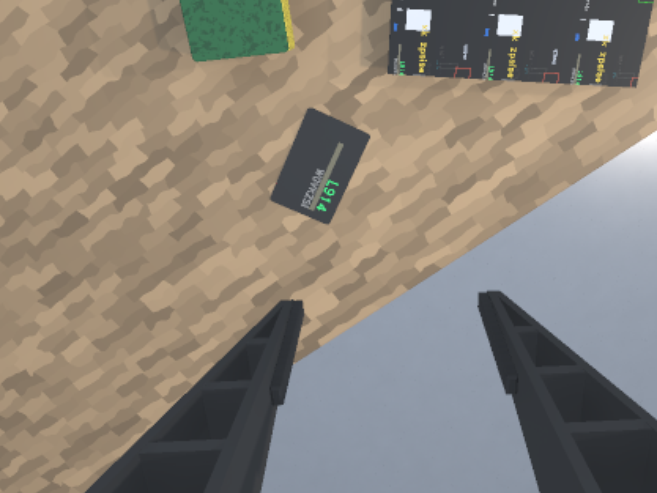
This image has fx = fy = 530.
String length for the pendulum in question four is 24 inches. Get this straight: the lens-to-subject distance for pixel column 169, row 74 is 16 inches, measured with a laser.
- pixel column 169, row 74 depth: 16 inches.
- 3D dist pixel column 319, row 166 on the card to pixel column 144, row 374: 10.2 inches.
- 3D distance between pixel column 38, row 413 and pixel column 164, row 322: 6.5 inches.
